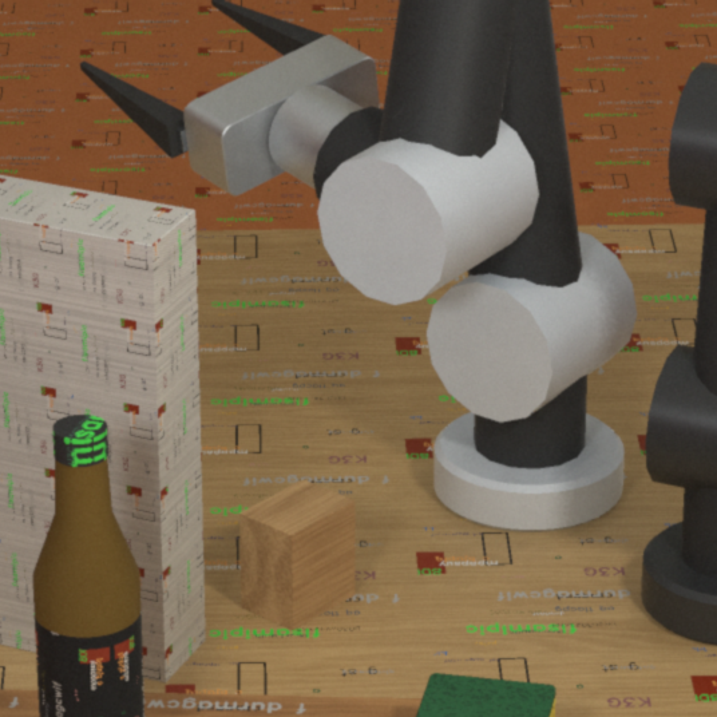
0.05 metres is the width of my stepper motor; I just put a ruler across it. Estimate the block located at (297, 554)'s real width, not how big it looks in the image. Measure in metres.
0.07 metres
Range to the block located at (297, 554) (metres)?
2.2 metres
